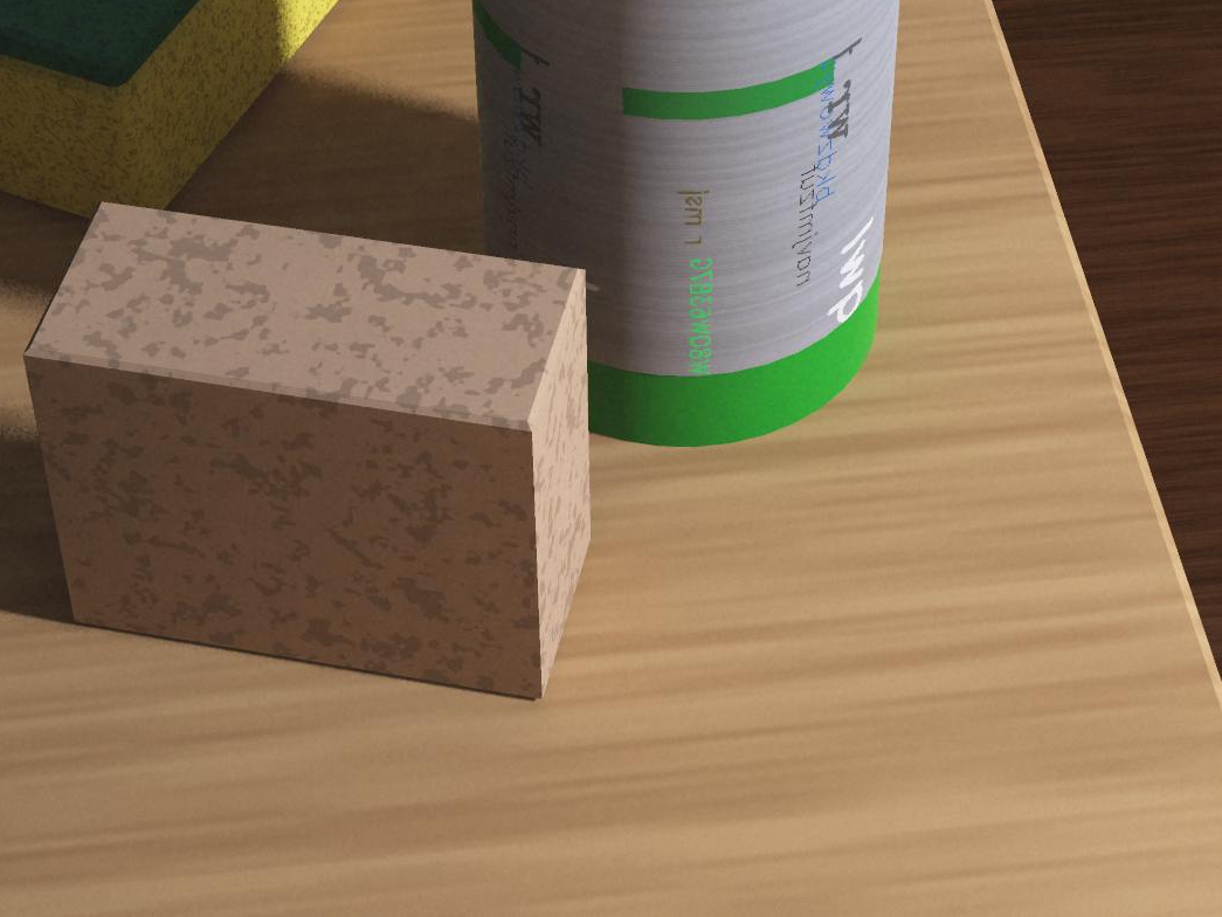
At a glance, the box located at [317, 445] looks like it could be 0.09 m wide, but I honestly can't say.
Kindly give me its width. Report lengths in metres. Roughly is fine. 0.08
